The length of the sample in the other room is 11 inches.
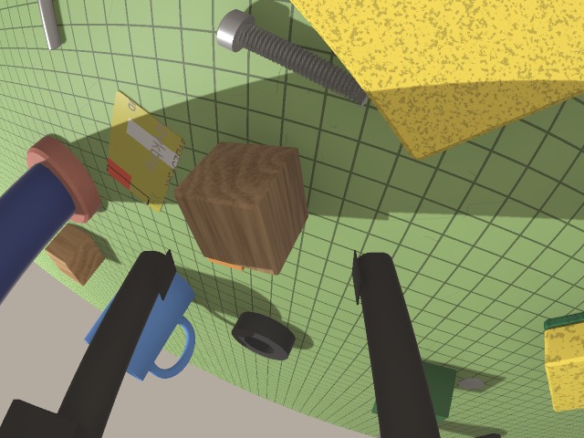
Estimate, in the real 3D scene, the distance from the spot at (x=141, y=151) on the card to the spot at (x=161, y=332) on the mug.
6.7 inches
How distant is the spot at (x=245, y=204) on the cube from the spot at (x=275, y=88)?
2 inches
